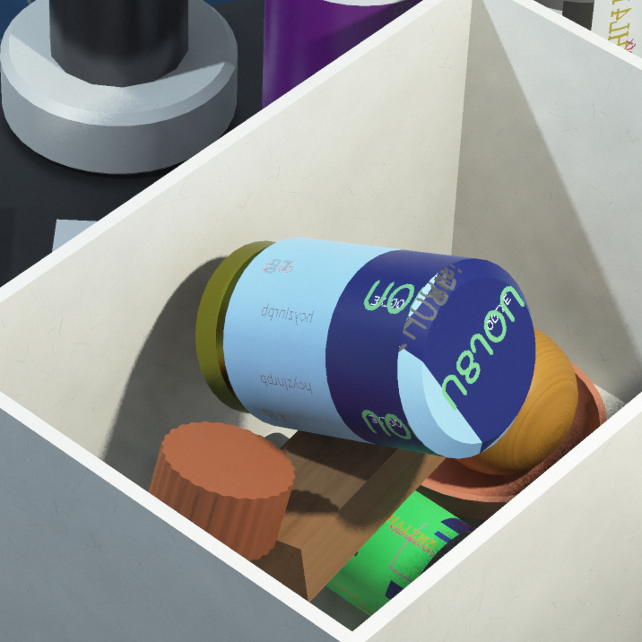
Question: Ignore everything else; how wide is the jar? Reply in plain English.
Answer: The true width of the jar is 2.7 in.

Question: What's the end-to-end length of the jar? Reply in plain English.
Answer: The span of the jar along its longest direction is 5 in.

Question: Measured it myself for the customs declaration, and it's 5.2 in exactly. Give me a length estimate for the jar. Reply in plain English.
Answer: The longest visible dimension of the jar is 5.2 in.

